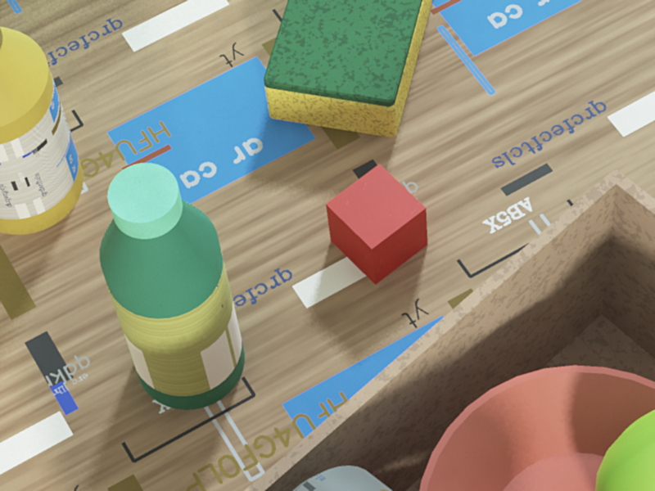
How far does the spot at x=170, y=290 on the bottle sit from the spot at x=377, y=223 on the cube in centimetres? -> I get 13.9 cm.
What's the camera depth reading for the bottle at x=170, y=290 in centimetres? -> That's 82.1 cm.
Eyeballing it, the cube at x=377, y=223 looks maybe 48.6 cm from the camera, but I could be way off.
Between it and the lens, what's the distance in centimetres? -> 92 cm or so.
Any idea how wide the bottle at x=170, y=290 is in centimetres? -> Around 5.2 cm across.
